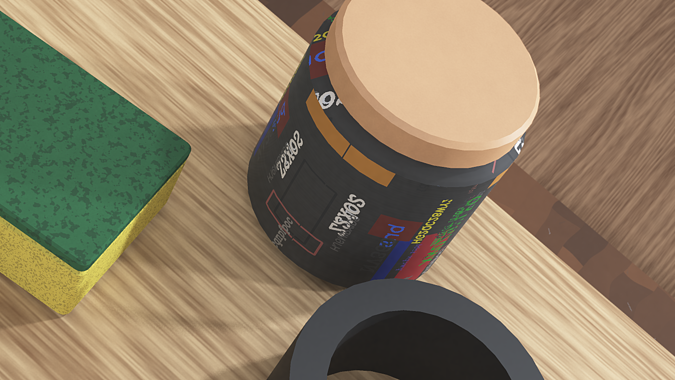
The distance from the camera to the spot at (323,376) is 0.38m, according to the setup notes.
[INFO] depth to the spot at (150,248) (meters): 0.43
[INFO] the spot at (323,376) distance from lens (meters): 0.38
